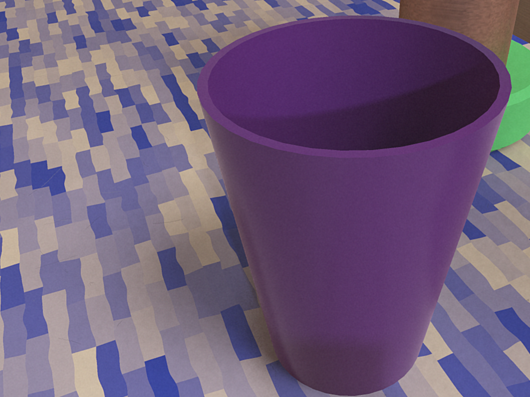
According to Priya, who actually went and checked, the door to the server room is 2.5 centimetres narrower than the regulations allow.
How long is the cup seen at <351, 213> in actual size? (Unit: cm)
Around 11.5 centimetres, longest side.
